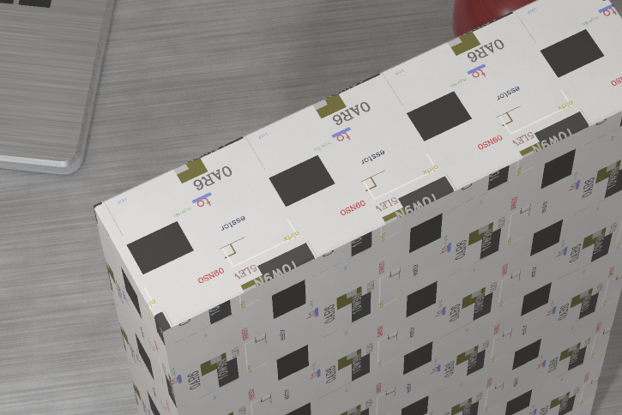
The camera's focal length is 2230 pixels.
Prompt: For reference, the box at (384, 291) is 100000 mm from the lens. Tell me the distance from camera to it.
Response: About 785 mm, going by the photo. Is 100000 mm a typo?

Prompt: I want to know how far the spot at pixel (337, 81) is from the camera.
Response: 1133 mm

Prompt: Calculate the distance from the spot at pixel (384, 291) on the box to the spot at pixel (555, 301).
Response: 116 mm

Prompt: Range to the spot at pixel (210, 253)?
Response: 734 mm

